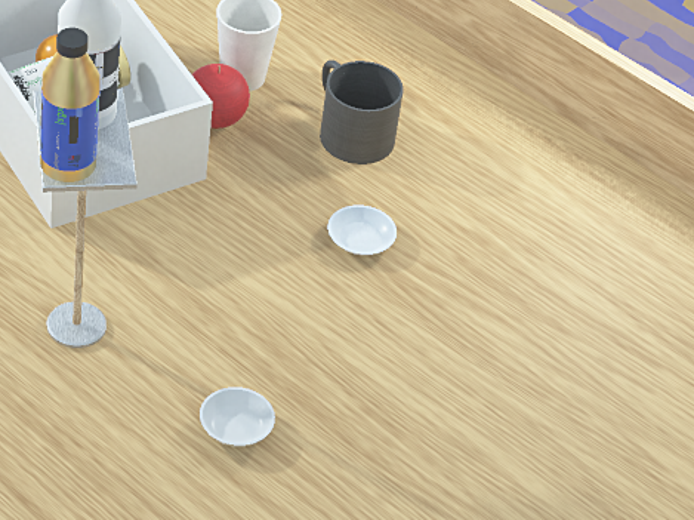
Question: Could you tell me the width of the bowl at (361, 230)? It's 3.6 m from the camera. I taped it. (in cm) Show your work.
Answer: Depth ≈ 360.0 cm (from the question)
Edge pixels: (329, 230), (395, 230)
Size in the image = 395 − 329 = 66 px
Focal length ≈ 2260 px
Actual size = depth × size in the image ÷ focal length = 360.0 × 66 ÷ 2260 = 10.5 cm
